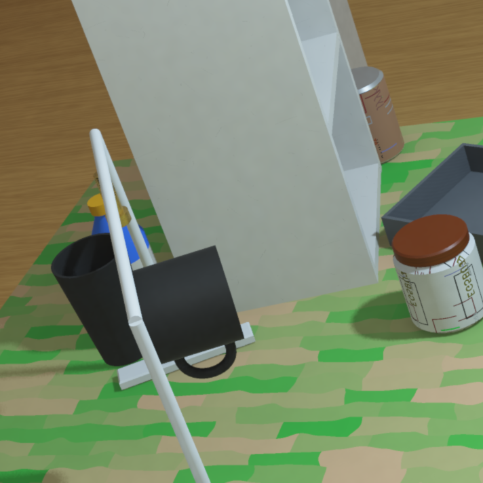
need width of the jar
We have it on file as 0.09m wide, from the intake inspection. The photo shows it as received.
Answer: The answer is 0.09m.
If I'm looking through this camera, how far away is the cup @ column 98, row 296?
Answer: Depth: 1.58m.
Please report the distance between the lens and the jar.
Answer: It's 1.72m away.
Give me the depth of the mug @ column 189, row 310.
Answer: Depth: 1.46m.
